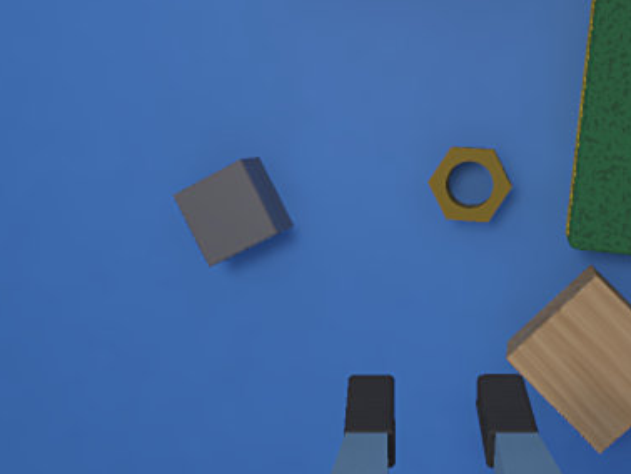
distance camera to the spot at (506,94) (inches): 11.5
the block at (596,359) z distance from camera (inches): 10.7
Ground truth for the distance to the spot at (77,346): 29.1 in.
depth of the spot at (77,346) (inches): 29.1
